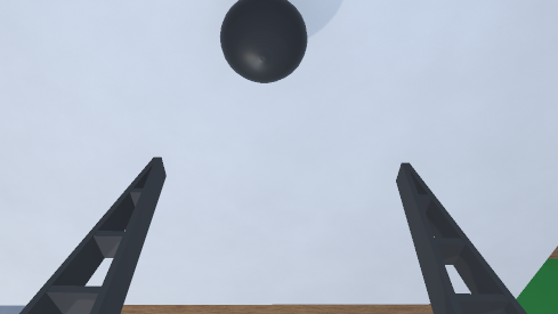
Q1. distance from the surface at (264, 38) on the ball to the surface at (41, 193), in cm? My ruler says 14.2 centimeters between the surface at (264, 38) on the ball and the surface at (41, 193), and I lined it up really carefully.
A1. 14.2

